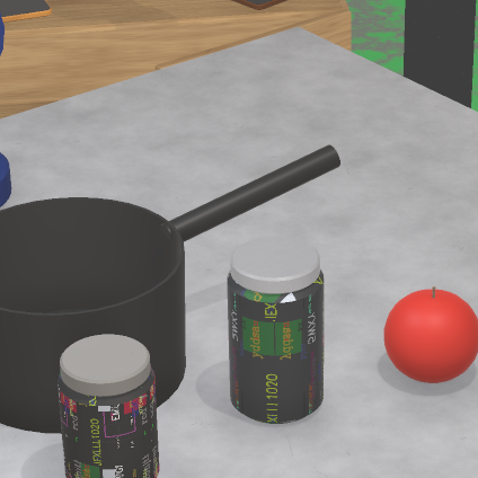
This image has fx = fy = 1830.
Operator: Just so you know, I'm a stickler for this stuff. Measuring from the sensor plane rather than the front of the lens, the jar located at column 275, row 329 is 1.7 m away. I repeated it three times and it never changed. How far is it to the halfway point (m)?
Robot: 0.85
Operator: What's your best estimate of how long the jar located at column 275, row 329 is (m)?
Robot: 0.18
